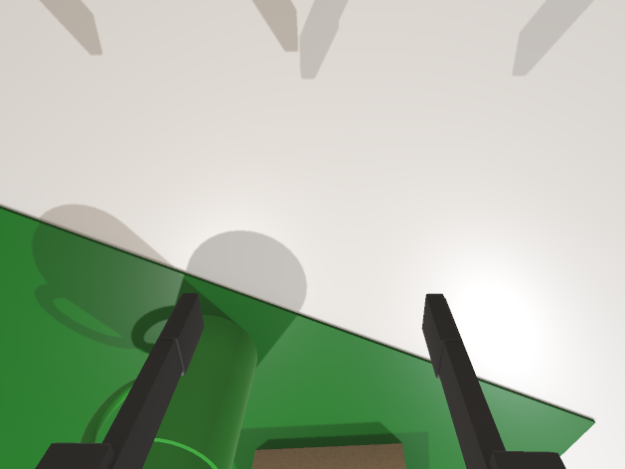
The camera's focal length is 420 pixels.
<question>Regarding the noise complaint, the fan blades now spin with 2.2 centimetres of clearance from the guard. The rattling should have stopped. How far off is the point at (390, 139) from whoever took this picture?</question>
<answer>The z-distance from the camera to the point at (390, 139) is 27.2 centimetres.</answer>
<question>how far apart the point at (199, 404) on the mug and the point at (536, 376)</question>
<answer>The point at (199, 404) on the mug and the point at (536, 376) are 27.2 centimetres apart.</answer>
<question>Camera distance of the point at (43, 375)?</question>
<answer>The distance between the lens and the point at (43, 375) is 37.7 centimetres.</answer>
